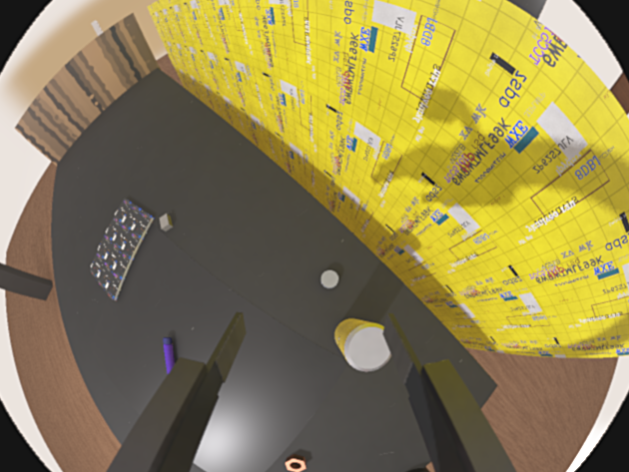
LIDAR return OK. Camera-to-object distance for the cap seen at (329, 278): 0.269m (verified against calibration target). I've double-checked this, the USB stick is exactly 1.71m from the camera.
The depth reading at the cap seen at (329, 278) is 0.269m.
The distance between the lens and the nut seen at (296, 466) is 0.182m.
